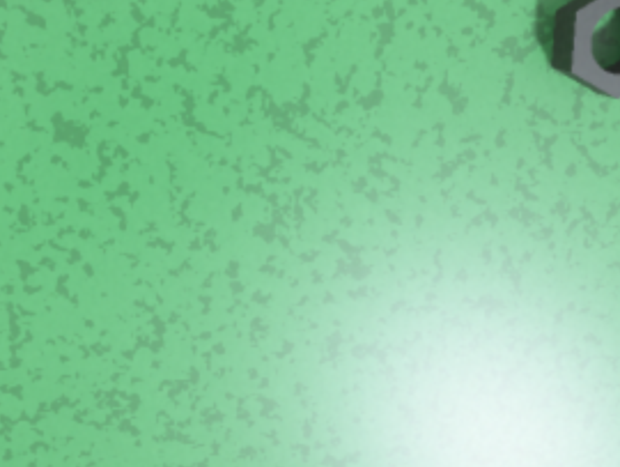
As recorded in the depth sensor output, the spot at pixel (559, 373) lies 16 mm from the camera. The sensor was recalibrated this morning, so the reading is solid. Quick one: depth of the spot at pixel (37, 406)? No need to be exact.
15 cm
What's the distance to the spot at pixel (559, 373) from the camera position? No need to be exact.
That 16 mm doesn't fit this picture. I'd estimate 16 cm.
